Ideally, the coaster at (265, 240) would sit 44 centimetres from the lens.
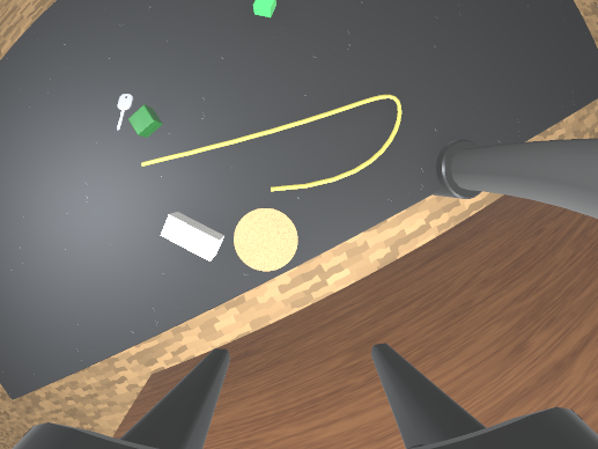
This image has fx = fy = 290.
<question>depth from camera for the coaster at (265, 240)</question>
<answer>roughly 39.4 centimetres</answer>
